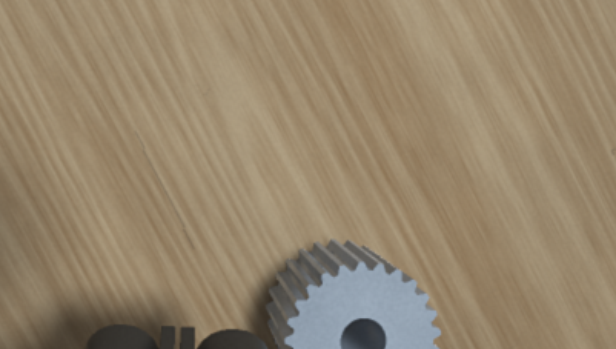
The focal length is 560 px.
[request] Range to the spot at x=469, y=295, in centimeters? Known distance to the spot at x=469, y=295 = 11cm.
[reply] 11
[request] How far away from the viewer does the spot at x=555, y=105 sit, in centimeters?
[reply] 10.9
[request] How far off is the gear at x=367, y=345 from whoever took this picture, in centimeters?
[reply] 9.6
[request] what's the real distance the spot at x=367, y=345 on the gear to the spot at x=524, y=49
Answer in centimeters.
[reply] 5.7
